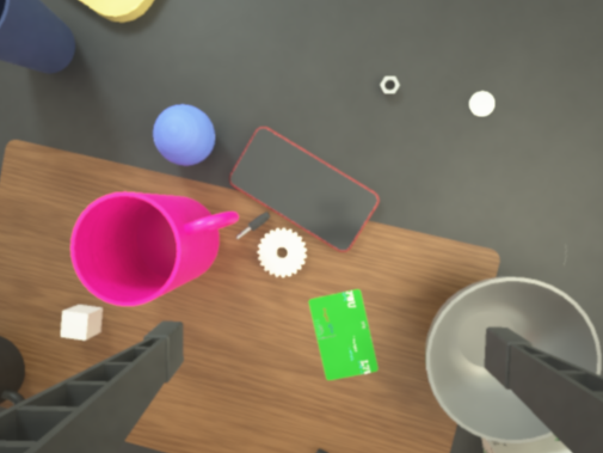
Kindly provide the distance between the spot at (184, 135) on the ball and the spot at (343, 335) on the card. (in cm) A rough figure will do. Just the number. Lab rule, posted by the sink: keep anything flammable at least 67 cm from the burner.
25
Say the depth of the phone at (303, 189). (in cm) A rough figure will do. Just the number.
40
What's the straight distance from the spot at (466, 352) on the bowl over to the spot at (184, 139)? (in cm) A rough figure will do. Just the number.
34
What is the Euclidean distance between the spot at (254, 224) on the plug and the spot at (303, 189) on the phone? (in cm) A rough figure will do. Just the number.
6
